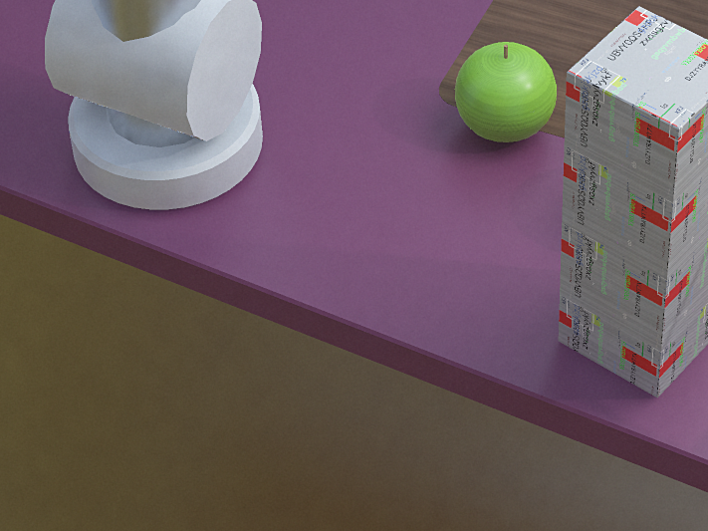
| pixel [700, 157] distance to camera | 1.29 m |
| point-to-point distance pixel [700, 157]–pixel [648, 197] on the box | 0.04 m |
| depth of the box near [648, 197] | 1.3 m |
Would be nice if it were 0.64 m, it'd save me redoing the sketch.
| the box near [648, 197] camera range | 1.3 m |
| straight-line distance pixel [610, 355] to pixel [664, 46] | 0.22 m |
